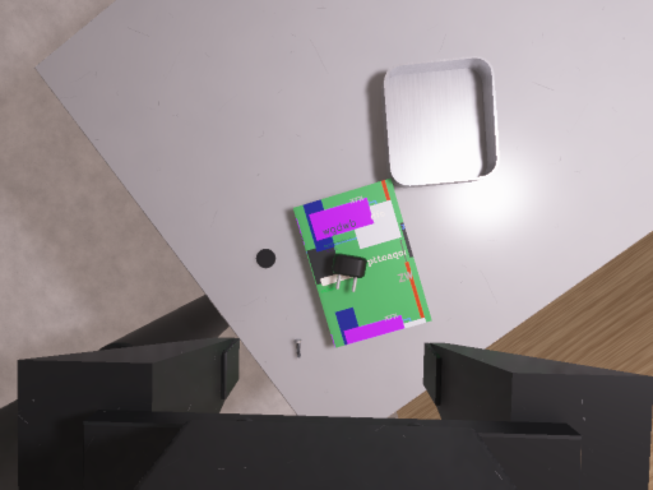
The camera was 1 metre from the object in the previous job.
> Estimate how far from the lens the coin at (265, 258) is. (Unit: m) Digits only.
0.484
